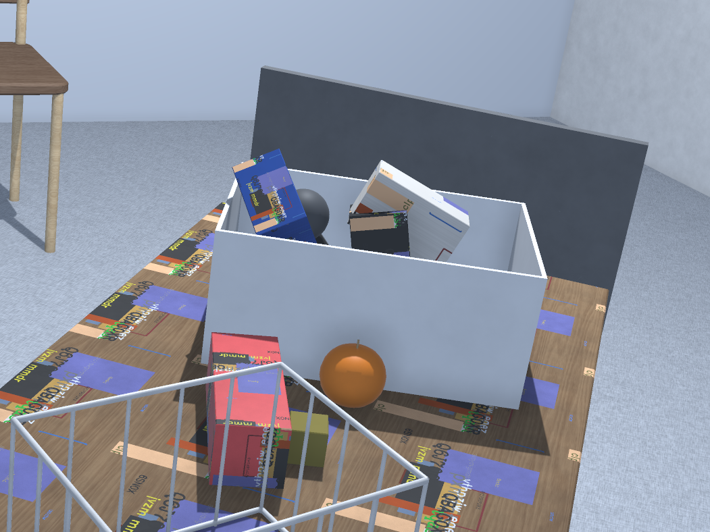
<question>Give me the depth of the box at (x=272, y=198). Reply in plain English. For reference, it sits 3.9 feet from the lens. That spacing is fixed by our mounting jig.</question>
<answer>The distance from the camera to the box at (x=272, y=198) is 3.9 feet.</answer>
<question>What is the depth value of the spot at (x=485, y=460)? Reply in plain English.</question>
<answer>Seen from the camera, the spot at (x=485, y=460) lies at a depth of 3.6 feet.</answer>
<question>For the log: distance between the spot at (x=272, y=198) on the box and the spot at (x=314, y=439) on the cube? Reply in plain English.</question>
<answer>From the spot at (x=272, y=198) on the box to the spot at (x=314, y=439) on the cube it is 0.9 feet.</answer>
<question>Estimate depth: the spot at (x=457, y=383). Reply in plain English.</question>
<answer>Seen from the camera, the spot at (x=457, y=383) lies at a depth of 3.9 feet.</answer>
